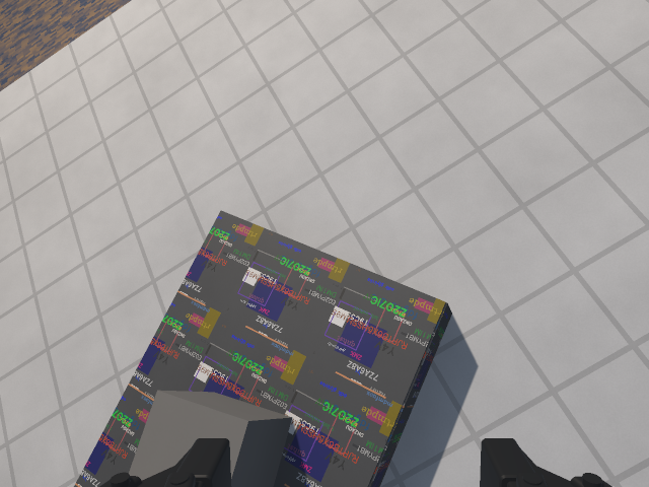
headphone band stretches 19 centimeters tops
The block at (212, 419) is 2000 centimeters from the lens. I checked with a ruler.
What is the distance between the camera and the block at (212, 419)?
That 2000 centimeters doesn't fit this picture. I'd estimate 20.4 centimeters.
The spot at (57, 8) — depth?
177.5 centimeters
